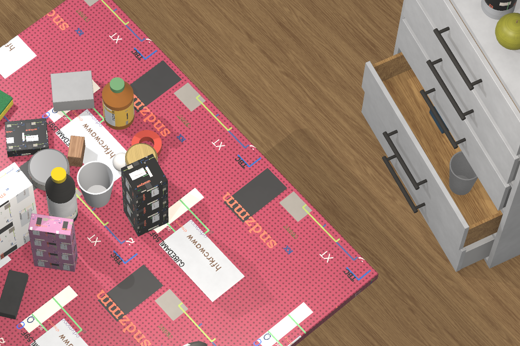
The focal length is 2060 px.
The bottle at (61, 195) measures 0.06 m across.
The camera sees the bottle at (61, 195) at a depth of 4.09 m.
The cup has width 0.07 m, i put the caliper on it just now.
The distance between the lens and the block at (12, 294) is 4.05 m.
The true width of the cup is 0.07 m.
